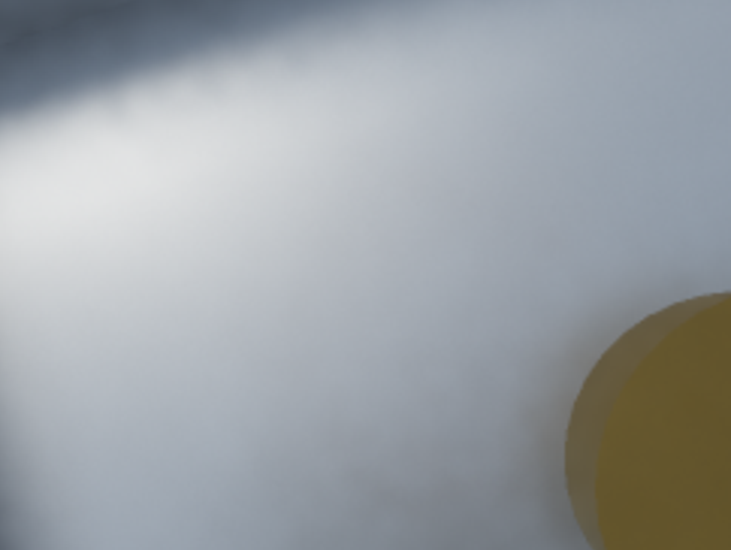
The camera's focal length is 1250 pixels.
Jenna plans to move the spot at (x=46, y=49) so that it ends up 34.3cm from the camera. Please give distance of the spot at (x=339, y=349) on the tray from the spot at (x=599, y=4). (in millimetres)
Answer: 72 millimeters
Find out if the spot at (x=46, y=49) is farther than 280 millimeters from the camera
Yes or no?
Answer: no
